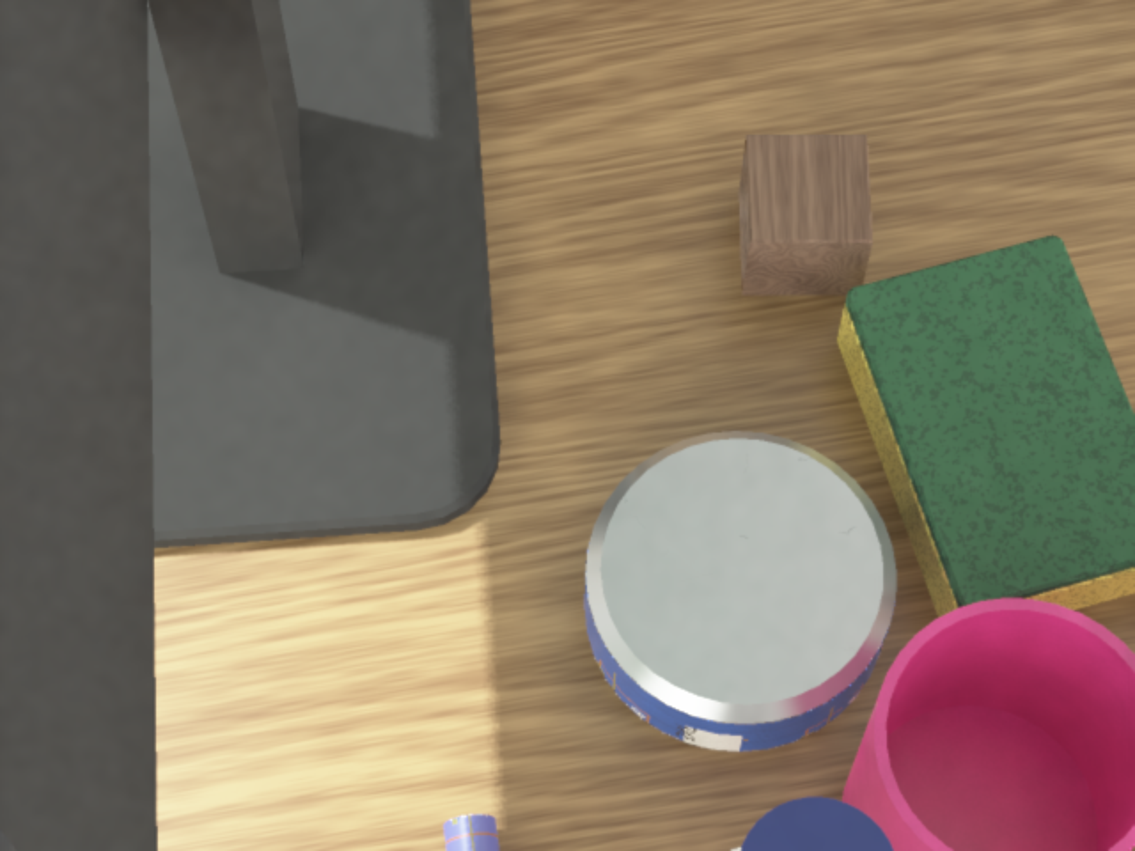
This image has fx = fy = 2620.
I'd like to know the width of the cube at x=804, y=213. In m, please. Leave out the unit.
0.037
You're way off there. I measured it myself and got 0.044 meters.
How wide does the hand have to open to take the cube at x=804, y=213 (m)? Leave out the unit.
0.044
